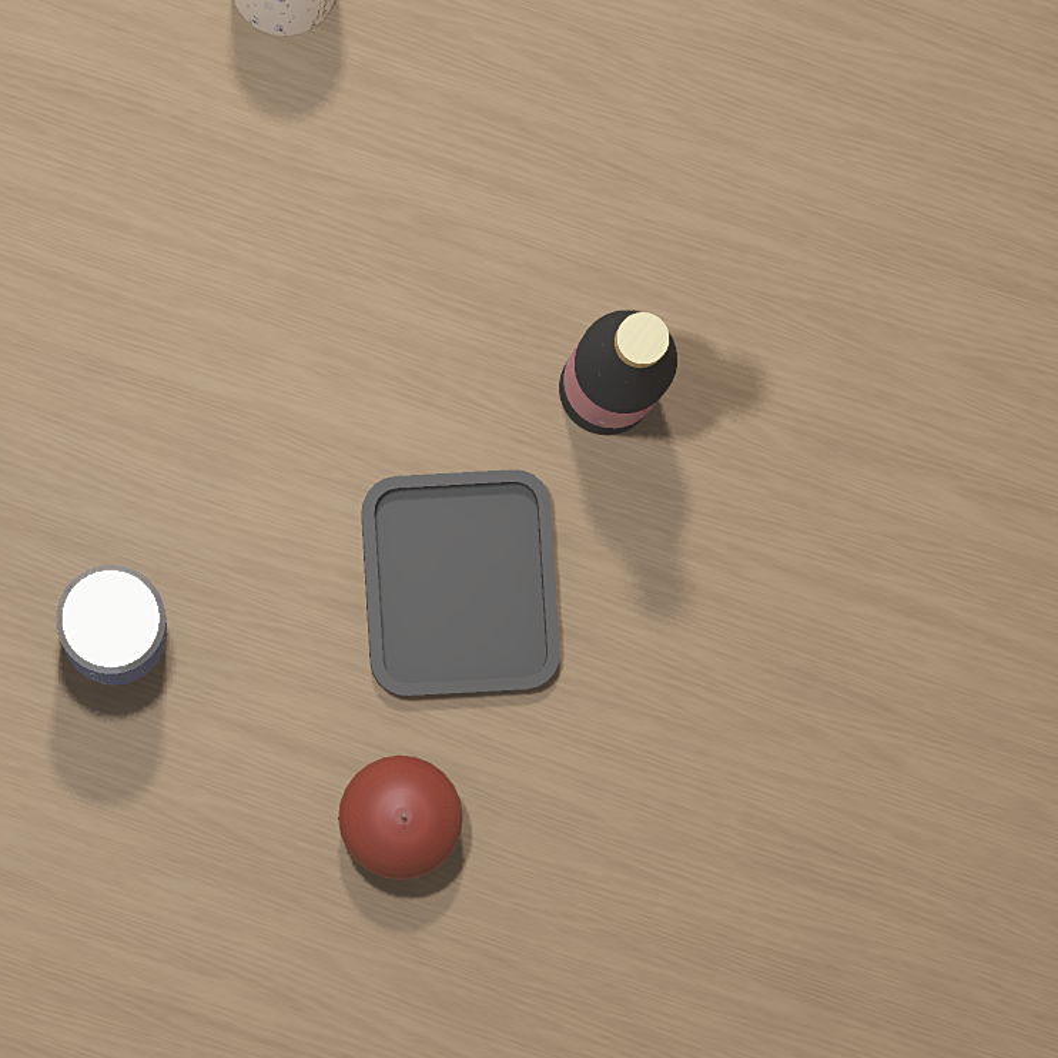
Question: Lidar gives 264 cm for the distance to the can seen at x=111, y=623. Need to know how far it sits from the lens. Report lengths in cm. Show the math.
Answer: Distance ≈ 264.0 cm (as stated)
There's nothing to calculate: the depth is 264.0 cm.
